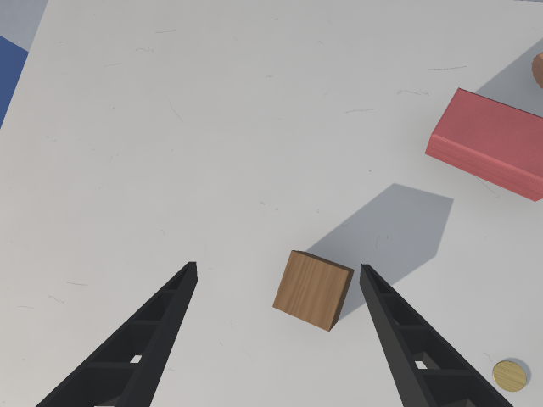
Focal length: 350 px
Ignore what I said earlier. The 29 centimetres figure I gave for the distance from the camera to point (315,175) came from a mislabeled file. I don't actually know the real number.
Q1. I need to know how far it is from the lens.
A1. about 28.7 centimetres

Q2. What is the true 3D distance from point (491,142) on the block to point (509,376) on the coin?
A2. about 14.9 centimetres

